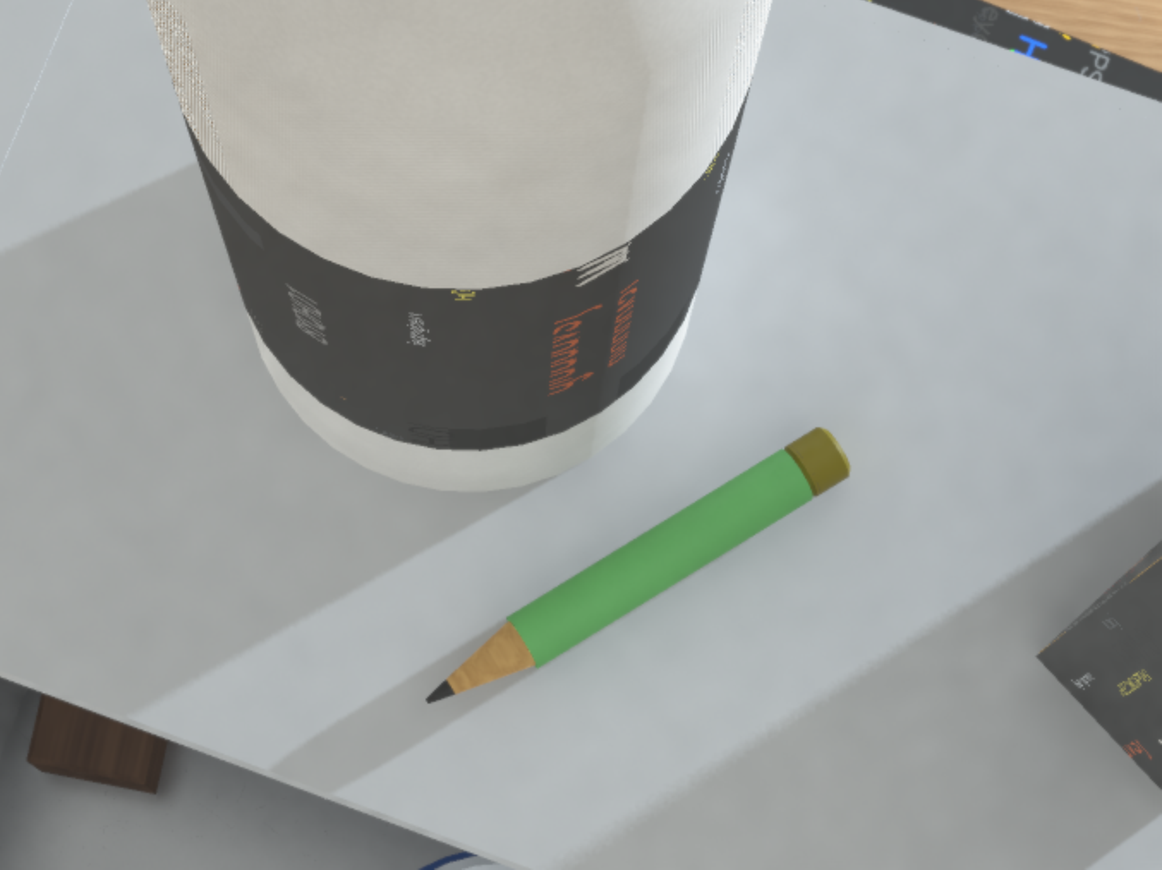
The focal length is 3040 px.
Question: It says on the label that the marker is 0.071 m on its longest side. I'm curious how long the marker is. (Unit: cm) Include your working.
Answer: Actual span ≈ 7.1 cm (as stated)
No estimate is needed, so the answer is 7.1 cm.
